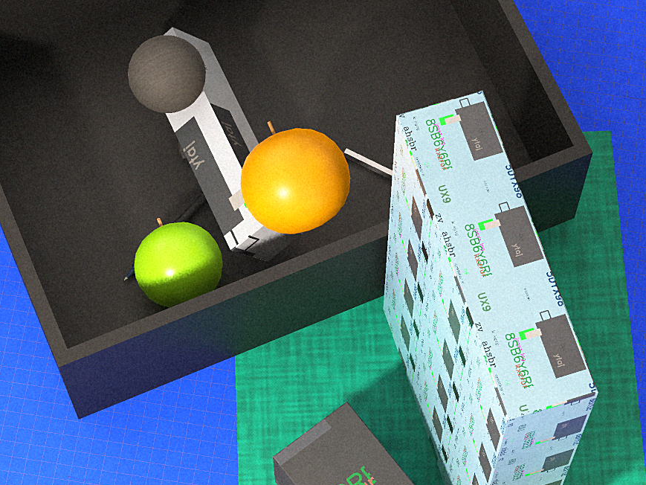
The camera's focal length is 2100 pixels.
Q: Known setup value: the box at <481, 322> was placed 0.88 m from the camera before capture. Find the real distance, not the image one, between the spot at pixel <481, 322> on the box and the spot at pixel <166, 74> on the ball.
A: ~0.298 m.
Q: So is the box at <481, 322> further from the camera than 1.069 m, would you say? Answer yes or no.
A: No.
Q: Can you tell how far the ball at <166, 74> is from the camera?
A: ~1.107 m.
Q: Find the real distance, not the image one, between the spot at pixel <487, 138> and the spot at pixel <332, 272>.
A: ~0.193 m.
